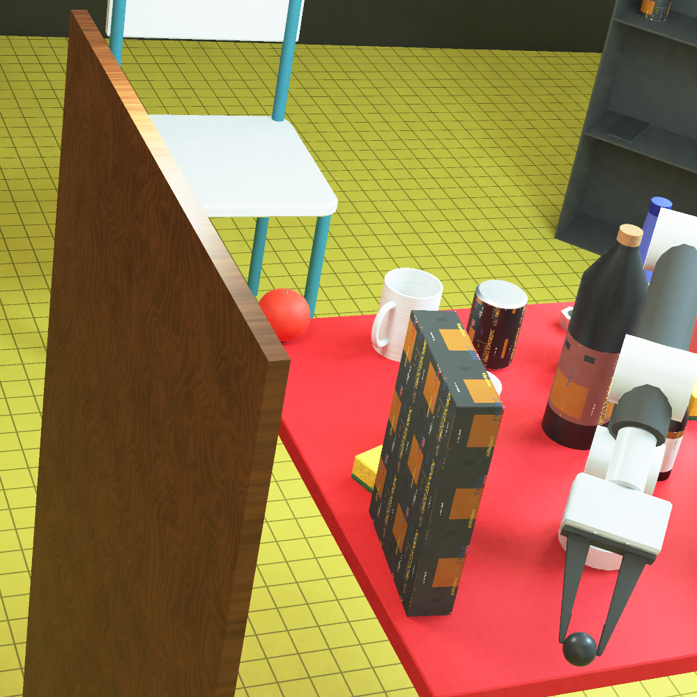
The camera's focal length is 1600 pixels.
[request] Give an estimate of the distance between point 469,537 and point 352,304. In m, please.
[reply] 2.14m.
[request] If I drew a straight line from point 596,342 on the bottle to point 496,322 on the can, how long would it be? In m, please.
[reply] 0.21m.
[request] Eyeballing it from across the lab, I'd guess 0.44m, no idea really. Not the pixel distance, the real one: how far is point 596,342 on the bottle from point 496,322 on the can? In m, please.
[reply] 0.21m.
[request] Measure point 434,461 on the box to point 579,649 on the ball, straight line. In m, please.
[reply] 0.25m.
